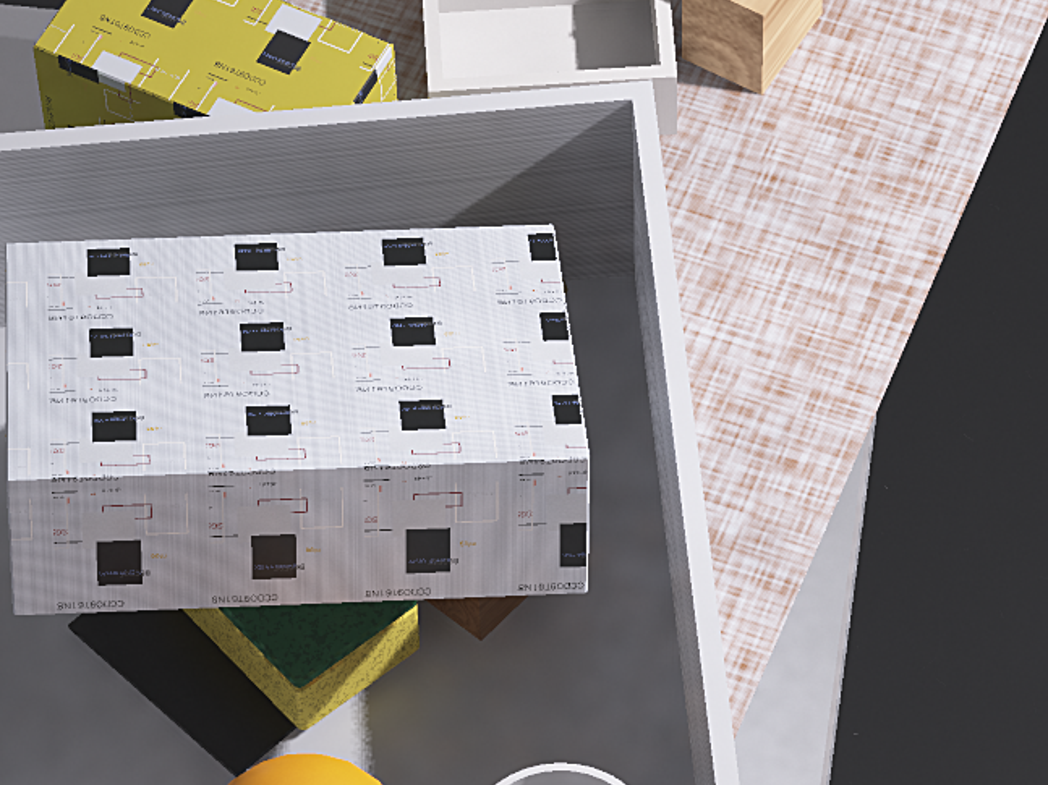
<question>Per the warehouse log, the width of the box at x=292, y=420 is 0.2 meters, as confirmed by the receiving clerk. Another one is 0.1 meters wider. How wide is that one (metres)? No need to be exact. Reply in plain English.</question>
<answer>Going by the figure you gave, it's 0.3 meters.</answer>
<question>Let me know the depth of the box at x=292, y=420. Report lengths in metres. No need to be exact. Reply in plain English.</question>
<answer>2 meters from the camera.</answer>
